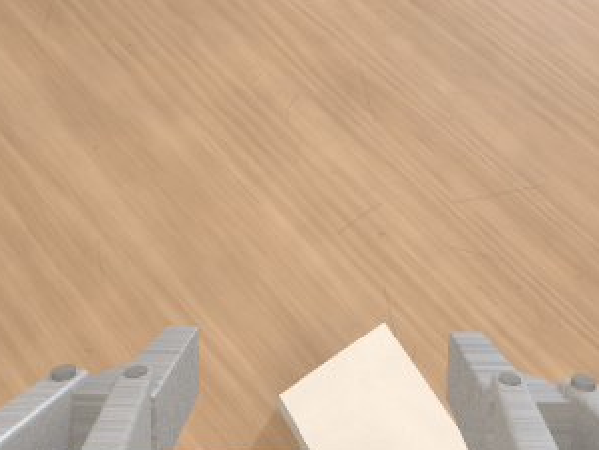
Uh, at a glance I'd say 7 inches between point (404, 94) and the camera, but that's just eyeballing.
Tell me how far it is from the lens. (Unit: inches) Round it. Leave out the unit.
14
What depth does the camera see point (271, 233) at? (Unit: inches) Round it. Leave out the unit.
13
